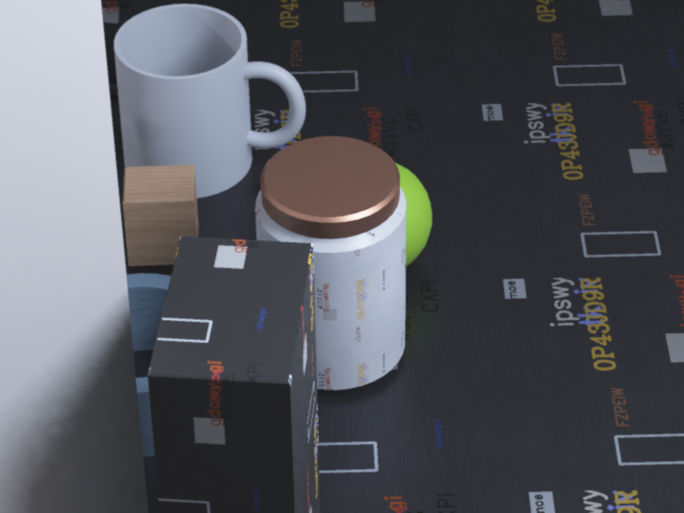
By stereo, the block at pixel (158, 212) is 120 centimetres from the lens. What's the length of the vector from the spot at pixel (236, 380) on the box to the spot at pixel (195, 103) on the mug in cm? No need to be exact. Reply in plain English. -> 34 centimetres
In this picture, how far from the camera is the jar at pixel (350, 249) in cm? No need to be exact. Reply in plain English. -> 109 centimetres from the camera.
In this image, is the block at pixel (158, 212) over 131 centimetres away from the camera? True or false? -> False
